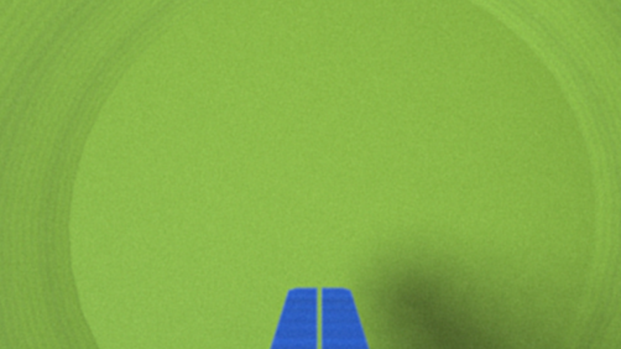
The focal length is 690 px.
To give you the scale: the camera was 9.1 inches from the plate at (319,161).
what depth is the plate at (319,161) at The depth is 9.1 inches.
